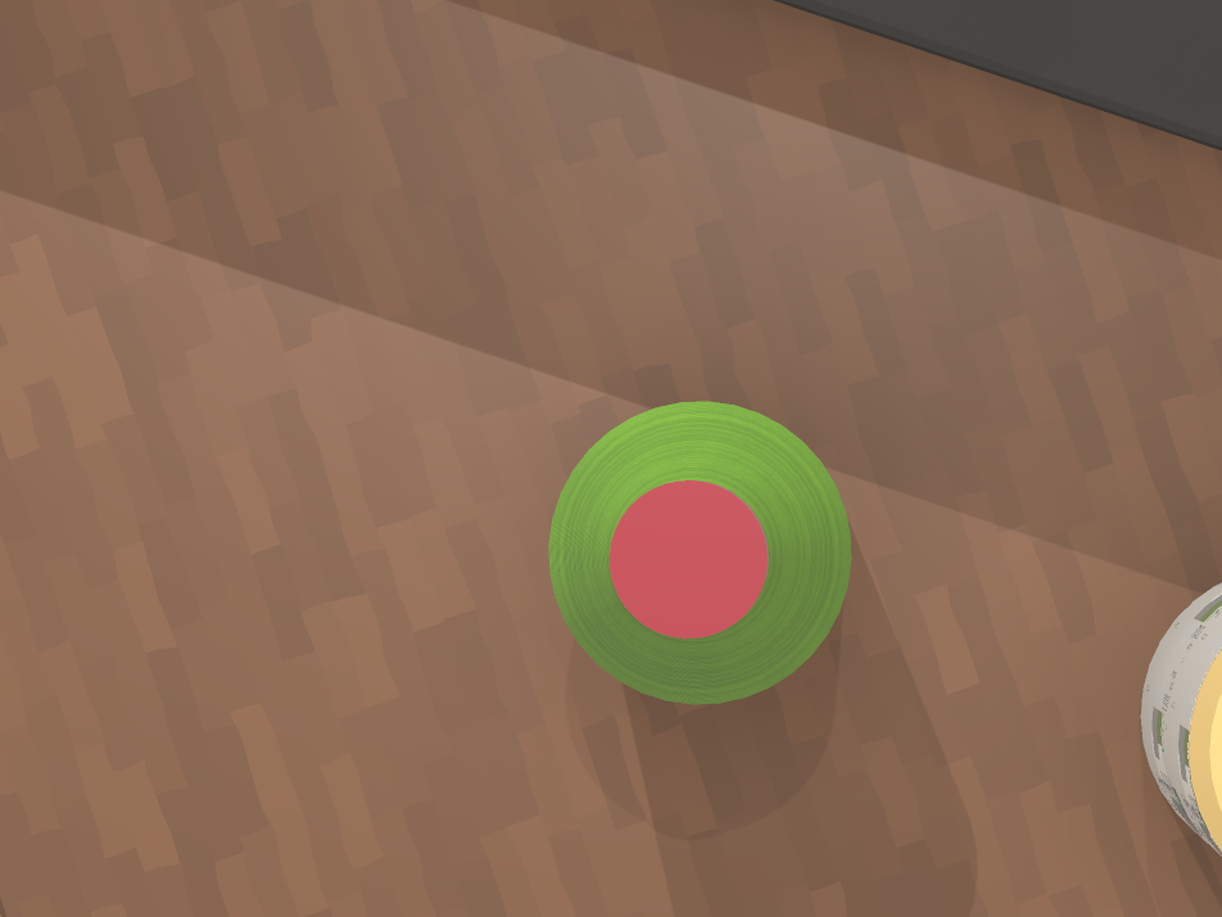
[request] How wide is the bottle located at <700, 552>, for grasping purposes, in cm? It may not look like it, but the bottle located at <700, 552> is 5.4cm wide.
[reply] 5.4cm
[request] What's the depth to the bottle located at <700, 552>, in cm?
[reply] Approximately 52cm
